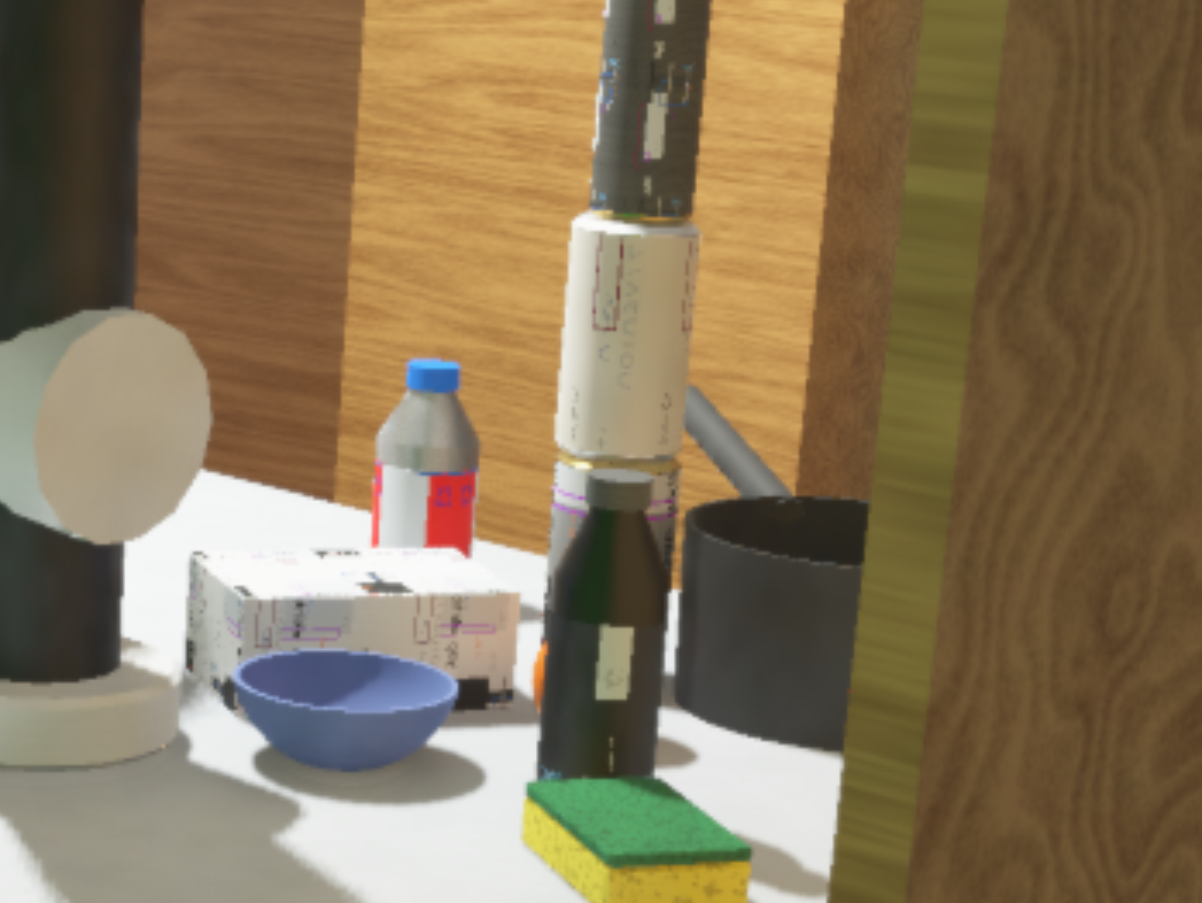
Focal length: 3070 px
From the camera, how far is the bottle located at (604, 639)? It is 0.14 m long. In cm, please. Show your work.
Physical span = 14.0 cm (your figure)
Edges: (594, 775), (621, 470)
Span in the image = √((621 − 594)² + (775 − 470)²) = 306 px
Distance = focal length × physical span ÷ span in the image = 3070 × 14.0 ÷ 306 = 140.5 cm
